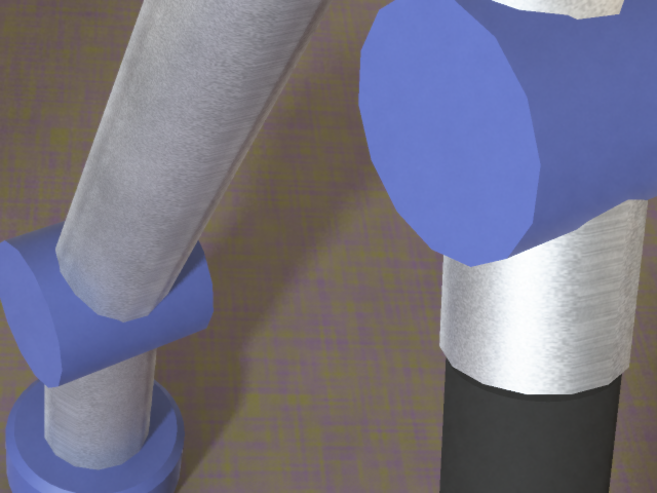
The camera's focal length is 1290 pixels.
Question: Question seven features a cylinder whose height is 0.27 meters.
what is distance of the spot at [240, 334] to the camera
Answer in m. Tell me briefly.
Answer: Around 0.727 meters.

